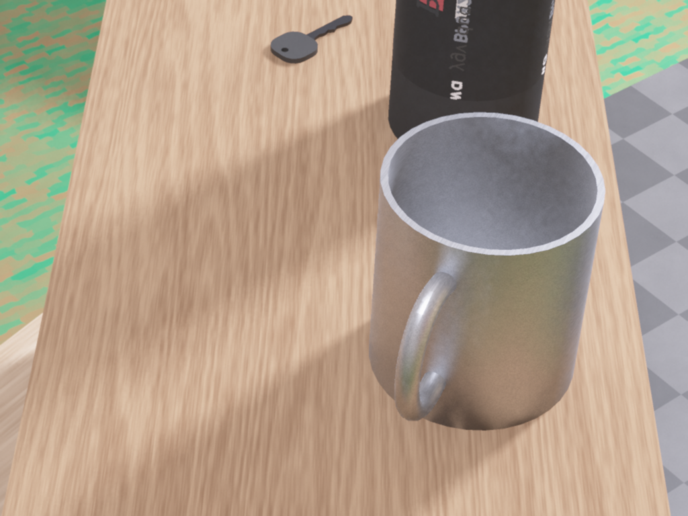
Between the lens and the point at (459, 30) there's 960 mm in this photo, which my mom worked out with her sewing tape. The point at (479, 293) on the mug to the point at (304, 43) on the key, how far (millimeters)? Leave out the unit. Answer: 341
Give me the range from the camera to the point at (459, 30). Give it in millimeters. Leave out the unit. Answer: 960
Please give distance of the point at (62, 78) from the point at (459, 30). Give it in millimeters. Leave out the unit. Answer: 2408
